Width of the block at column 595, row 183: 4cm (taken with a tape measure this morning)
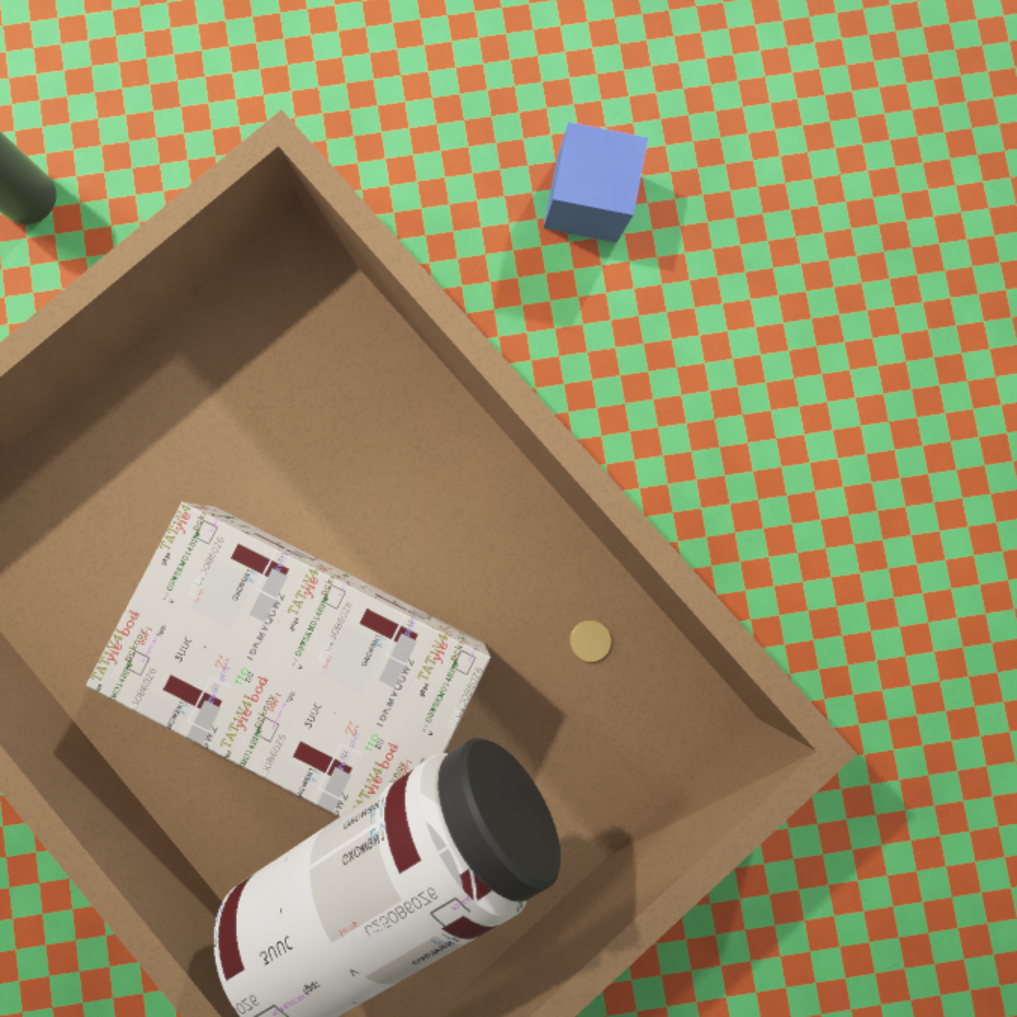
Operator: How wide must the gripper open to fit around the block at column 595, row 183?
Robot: 4cm.
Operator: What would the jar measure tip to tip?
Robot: 14cm.
